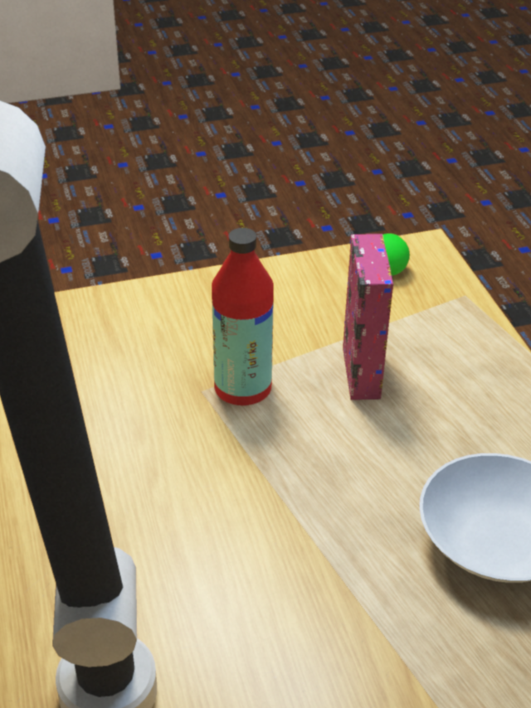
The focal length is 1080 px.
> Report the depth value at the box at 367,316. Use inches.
47.6 in
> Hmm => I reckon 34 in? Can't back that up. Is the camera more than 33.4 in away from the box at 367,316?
Yes
